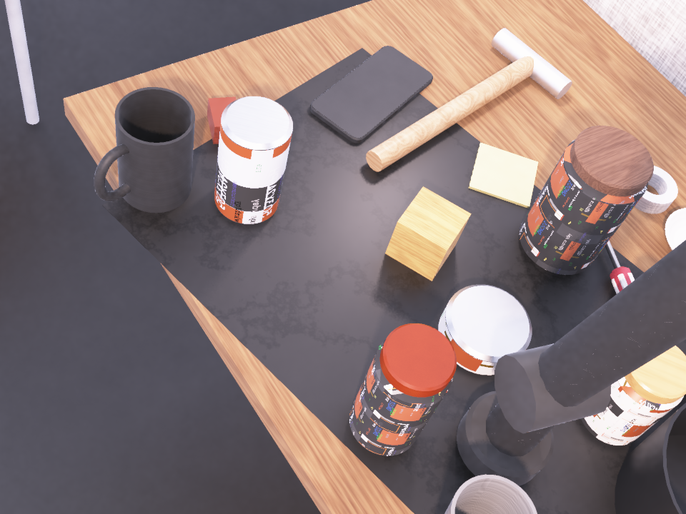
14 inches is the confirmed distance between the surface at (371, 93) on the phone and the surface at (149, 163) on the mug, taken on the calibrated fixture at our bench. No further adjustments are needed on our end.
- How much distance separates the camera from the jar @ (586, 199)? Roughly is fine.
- The distance from the camera to the jar @ (586, 199) is 36 inches.
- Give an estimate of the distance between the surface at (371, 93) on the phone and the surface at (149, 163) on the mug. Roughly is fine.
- Between the surface at (371, 93) on the phone and the surface at (149, 163) on the mug, the distance is 14 inches.
